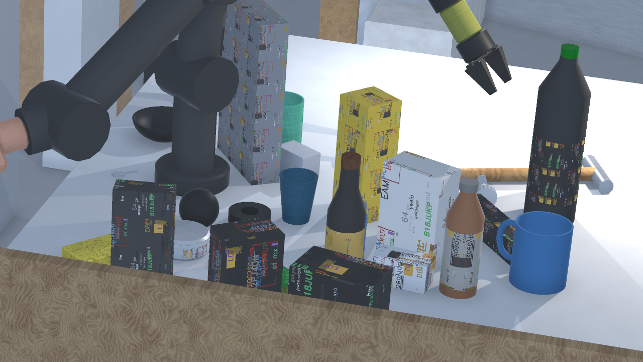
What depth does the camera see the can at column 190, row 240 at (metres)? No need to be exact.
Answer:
about 3.2 m
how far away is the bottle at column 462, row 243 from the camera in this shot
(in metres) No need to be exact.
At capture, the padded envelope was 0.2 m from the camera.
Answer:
about 3.1 m
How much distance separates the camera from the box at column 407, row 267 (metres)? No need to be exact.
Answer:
about 3.2 m
